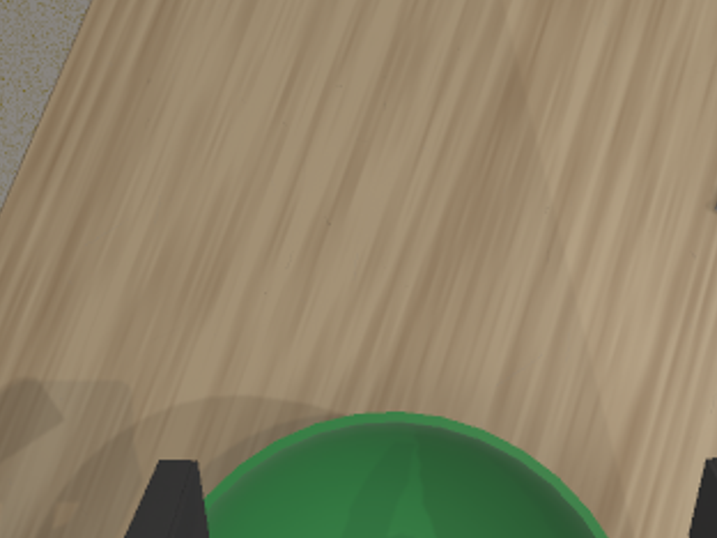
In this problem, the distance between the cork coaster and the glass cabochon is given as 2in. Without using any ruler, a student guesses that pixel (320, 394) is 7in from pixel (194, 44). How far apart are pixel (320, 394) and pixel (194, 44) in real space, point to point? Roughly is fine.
6in
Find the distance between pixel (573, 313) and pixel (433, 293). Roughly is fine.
2in
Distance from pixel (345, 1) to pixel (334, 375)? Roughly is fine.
6in
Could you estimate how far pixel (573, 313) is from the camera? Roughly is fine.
11in
